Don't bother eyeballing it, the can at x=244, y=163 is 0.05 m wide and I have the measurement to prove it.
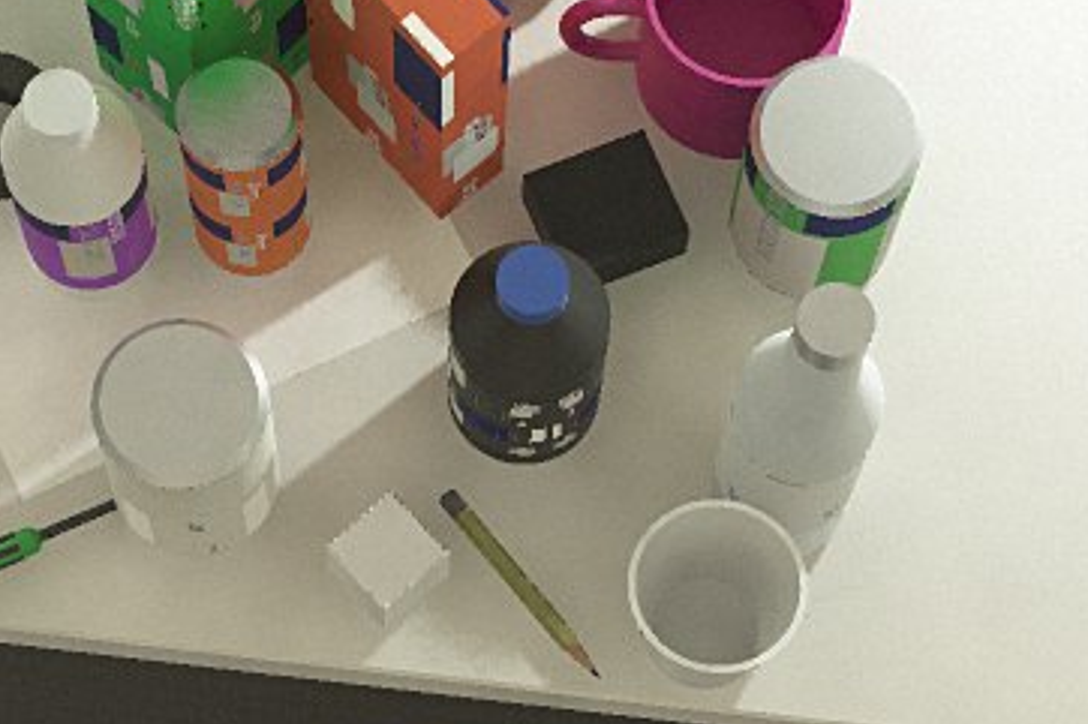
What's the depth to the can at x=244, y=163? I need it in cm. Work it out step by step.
Real size ≈ 5.0 cm, as given
Endpoints: (186, 170), (306, 159)
Apparent size = √((306 − 186)² + (170 − 159)²) = 121 px
Focal length ≈ 3420 px
Distance from the camera = focal length × real size ÷ apparent size = 3420 × 5.0 ÷ 121 = 141.3 cm
